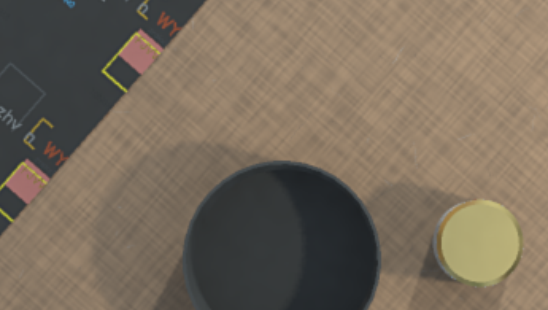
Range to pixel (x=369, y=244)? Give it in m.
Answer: It's roughly 2.37 meters from the lens.
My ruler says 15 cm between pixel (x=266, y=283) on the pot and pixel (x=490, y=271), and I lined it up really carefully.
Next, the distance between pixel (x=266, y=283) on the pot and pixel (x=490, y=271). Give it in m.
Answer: I get 0.15 meters.
